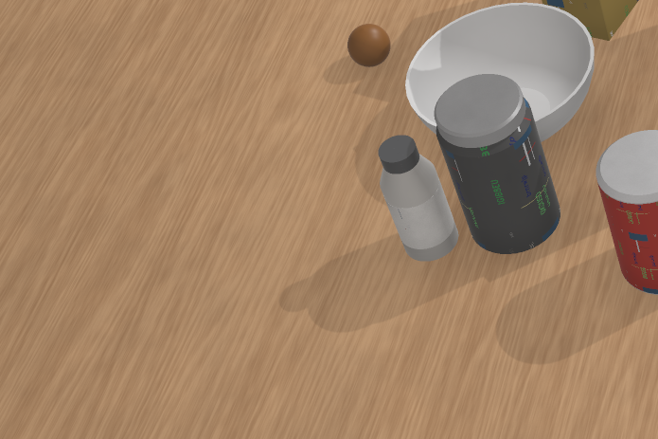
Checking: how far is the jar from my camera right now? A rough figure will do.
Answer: 1.25m.
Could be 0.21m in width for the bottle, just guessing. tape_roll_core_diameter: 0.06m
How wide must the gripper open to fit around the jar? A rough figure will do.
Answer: 0.07m.
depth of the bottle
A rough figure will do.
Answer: 1.29m.
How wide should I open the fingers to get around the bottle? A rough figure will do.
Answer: 0.04m.
